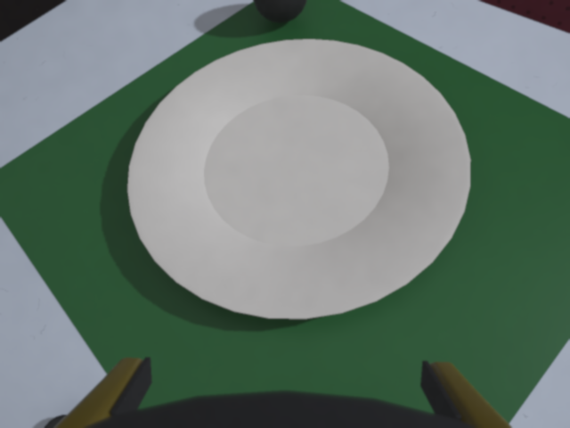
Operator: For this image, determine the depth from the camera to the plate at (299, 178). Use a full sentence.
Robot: The plate at (299, 178) has a depth from the camera of 24.4 cm.
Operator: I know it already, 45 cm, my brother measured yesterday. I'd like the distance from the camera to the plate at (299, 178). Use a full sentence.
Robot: In camera coordinates, the plate at (299, 178) has a depth of 45 cm.
